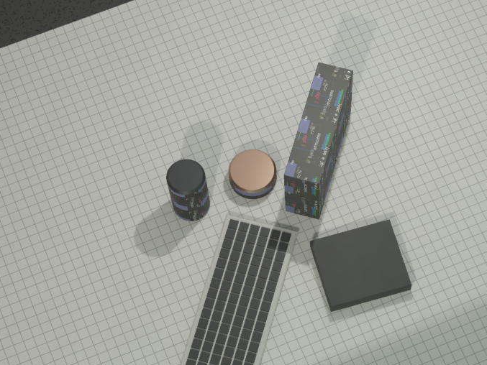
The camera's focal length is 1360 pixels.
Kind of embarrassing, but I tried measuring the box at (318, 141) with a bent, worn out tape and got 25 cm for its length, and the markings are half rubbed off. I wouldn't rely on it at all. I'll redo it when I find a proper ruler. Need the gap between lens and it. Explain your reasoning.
True size ≈ 26.2 cm
Edges: (296, 213), (339, 68)
Apparent size = √((339 - 296)² + (213 - 68)²) = 151 px
Distance = focal length · true size / apparent size = 1360 · 26.2 / 151 = 236.0 cm
